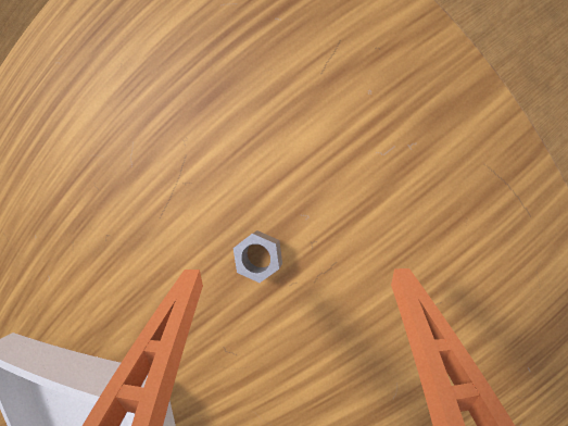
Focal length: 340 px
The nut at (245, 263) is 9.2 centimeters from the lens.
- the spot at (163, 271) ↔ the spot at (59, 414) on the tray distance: 10.3 centimeters
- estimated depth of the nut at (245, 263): 9.2 centimeters
